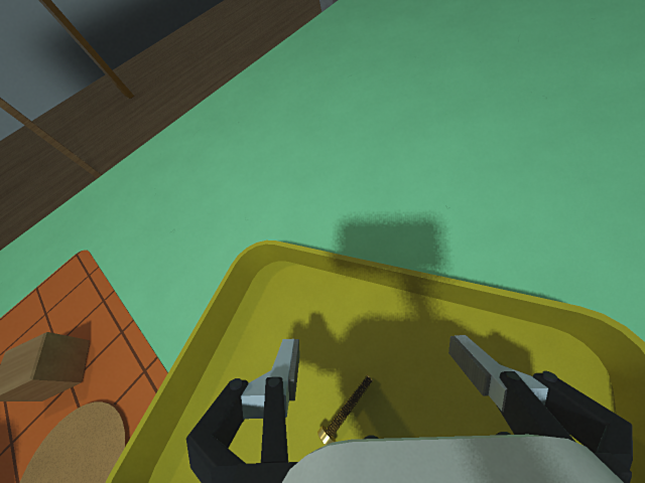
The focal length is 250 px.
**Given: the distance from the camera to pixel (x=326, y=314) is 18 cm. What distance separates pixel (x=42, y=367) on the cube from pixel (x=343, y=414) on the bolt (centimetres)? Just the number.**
22.1

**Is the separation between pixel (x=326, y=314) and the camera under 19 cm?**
Yes

